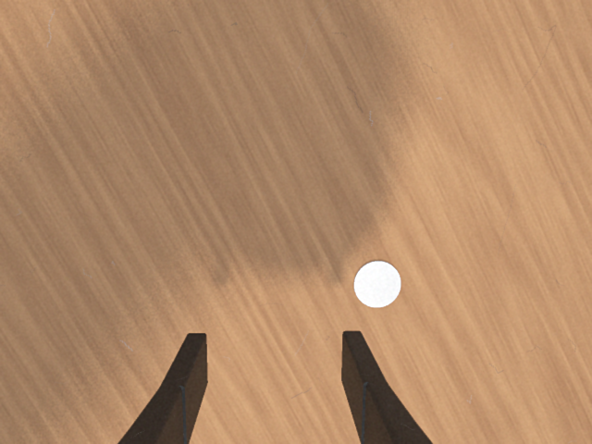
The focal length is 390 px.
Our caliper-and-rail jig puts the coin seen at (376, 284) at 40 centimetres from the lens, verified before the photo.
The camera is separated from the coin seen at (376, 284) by 40 centimetres.
